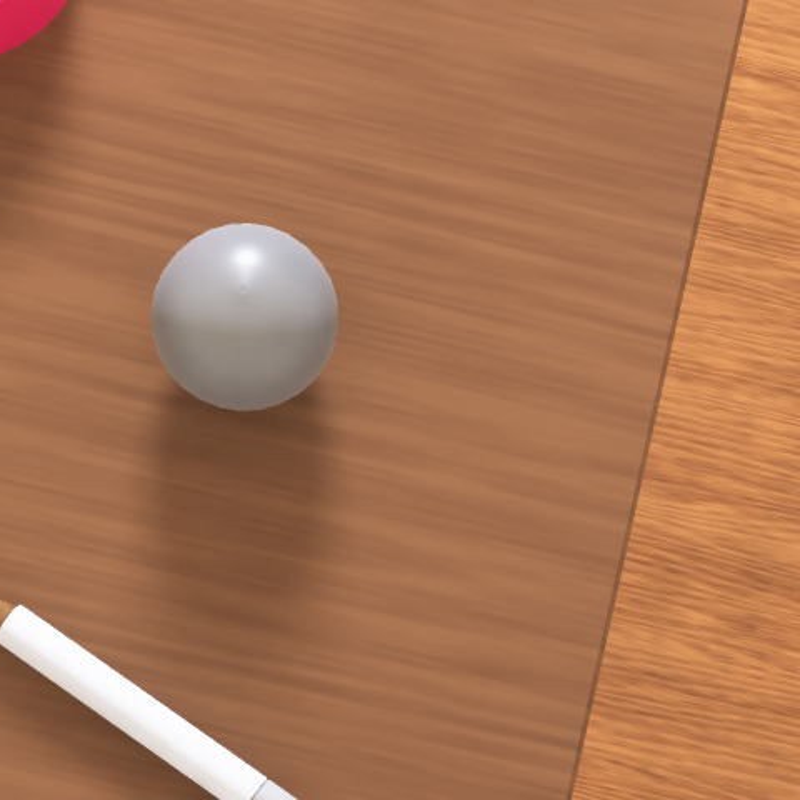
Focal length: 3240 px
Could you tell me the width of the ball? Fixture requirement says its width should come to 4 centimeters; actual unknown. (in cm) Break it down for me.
Distance from the camera ≈ 113.8 cm
Edge pixels: (152, 317), (337, 317)
Span in pixels = 337 − 152 = 185 px
Physical span = distance from the camera × span in pixels / focal length = 113.8 × 185 / 3240 = 6.5 cm
